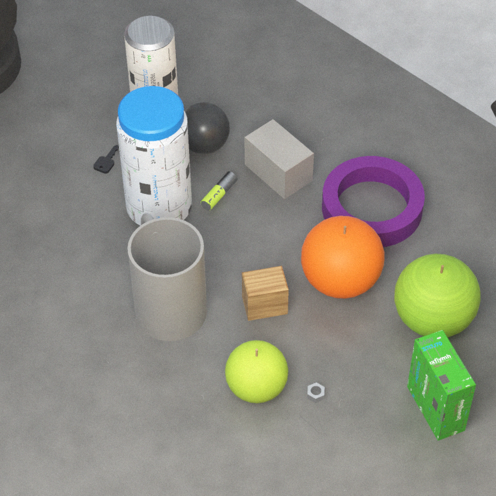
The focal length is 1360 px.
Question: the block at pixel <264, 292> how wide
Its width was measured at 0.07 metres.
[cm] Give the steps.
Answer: True size ≈ 7.0 cm (your figure)
Answer: 7.0 cm
